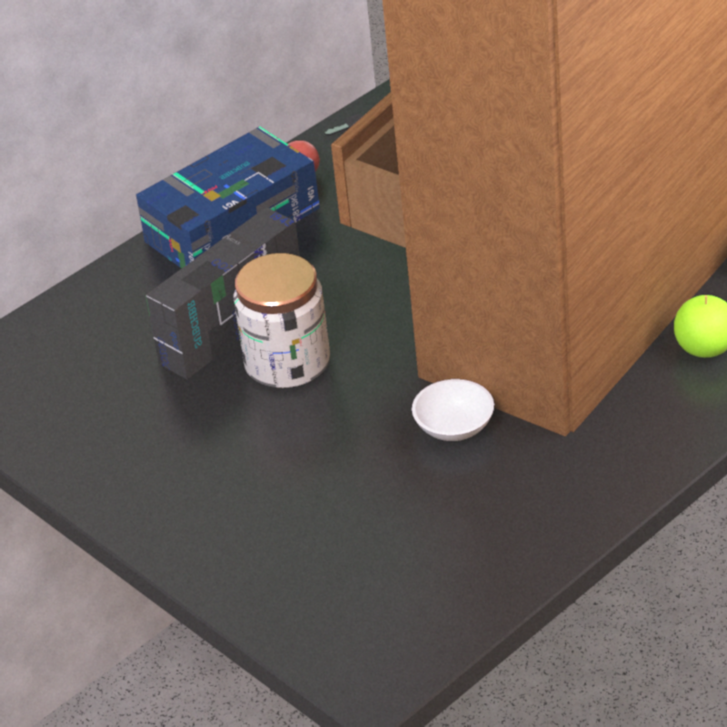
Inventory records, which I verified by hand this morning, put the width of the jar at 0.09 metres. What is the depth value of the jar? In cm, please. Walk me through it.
True size = 9.0 cm (given)
Edge pixels: (238, 327), (324, 313)
Apparent size = sqrt((324 - 238)^2 + (327 - 313)^2) = 87 px
Focal length: about 2380 px
Depth = focal length * true size / apparent size = 2380 * 9.0 / 87 = 246.2 cm
